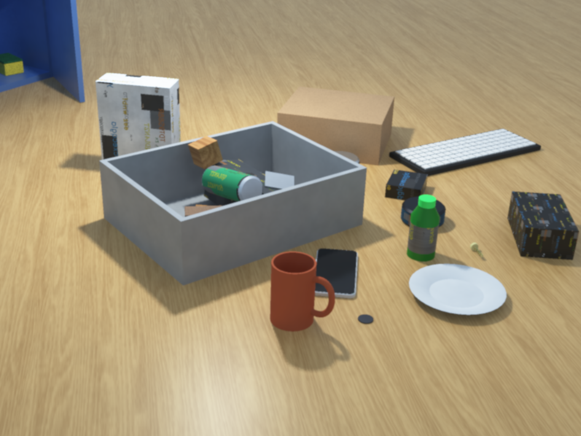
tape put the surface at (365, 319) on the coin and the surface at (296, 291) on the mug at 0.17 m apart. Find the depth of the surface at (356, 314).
1.6 m
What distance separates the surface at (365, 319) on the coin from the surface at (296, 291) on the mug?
0.17 m
